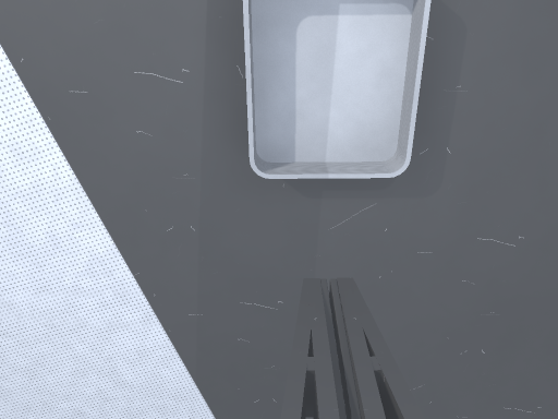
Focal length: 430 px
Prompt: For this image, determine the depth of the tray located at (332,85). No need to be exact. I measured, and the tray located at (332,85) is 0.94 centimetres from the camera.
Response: About 31 centimetres, going by the photo. Is 0.94 centimetres a typo?

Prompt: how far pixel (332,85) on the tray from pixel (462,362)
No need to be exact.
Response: Approx. 30 centimetres.

